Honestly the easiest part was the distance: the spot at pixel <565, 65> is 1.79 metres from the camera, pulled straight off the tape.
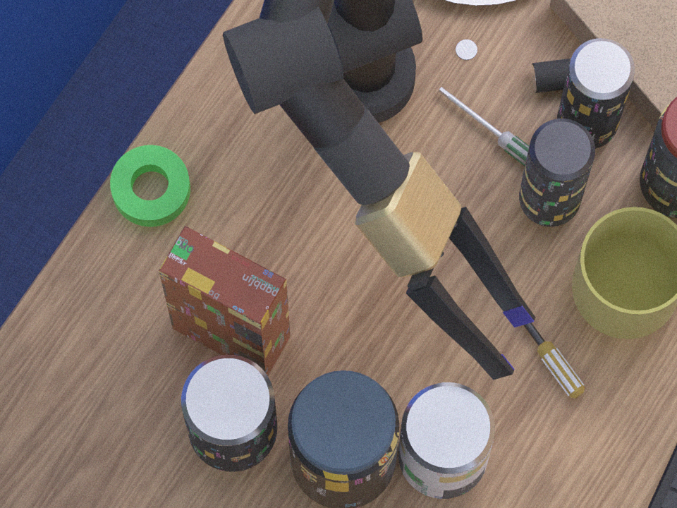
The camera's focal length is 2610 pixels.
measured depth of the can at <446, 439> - 1.65 metres.
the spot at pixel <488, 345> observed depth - 1.61 metres.
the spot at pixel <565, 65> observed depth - 1.79 metres.
